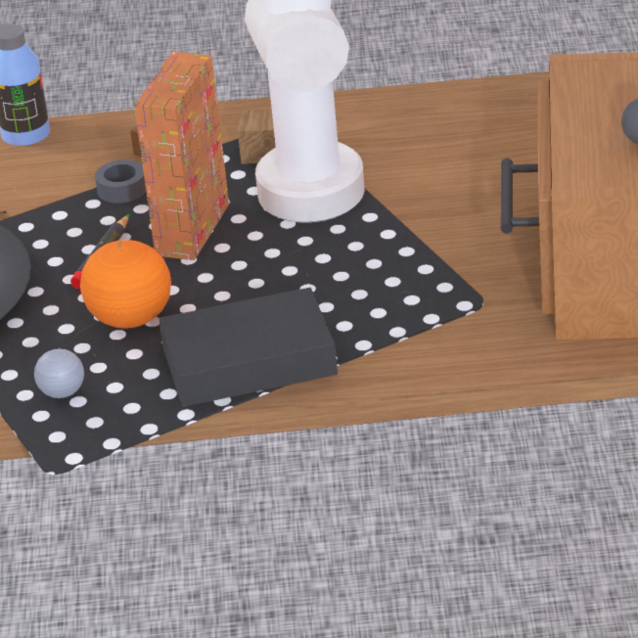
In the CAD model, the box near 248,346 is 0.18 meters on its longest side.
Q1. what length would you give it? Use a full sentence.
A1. The overall length of the box near 248,346 works out to 0.18 meters.

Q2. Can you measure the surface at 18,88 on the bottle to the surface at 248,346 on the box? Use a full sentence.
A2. Measured point to point, the surface at 18,88 on the bottle and the surface at 248,346 on the box are 0.61 meters apart.

